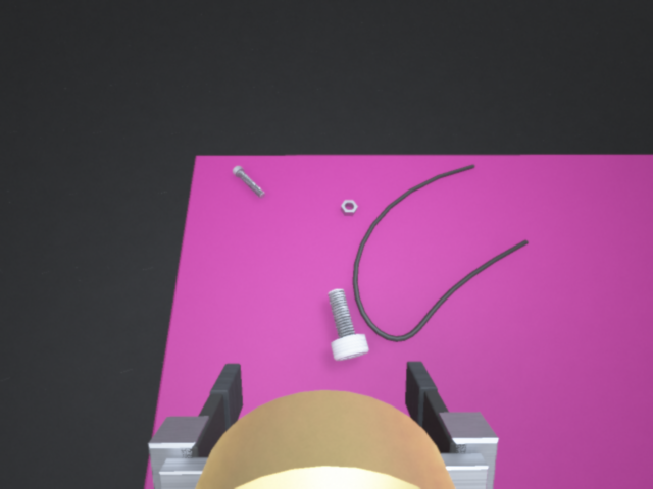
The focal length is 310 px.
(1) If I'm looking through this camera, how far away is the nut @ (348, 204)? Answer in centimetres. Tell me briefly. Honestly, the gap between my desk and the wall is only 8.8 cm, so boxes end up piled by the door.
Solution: The camera sees the nut @ (348, 204) at a depth of 35.1 cm.
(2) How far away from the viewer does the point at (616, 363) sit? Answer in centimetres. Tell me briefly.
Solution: The point at (616, 363) is at a depth of 29.3 cm.
